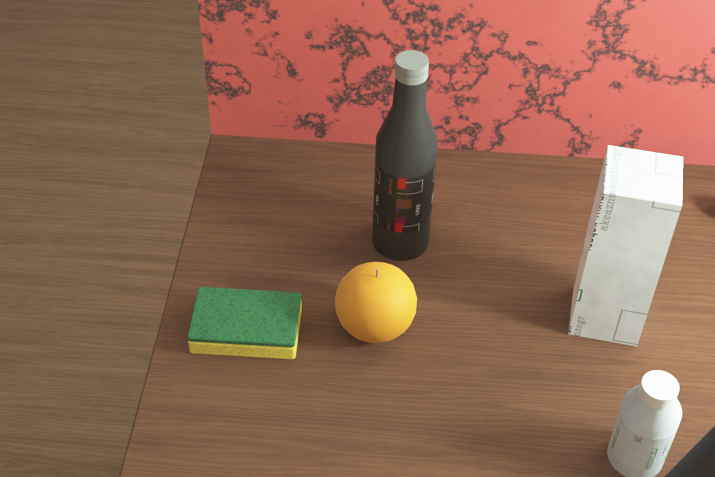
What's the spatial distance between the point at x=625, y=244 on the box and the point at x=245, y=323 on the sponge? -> approx. 14.1 inches
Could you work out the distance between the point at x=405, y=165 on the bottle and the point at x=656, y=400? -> approx. 12.5 inches
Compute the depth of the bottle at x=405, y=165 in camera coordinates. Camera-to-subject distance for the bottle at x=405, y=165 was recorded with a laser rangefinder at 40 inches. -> 40 inches
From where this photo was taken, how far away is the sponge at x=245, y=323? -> approx. 39.9 inches
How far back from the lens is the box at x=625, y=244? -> approx. 37.2 inches
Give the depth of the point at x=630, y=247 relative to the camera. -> approx. 37.2 inches
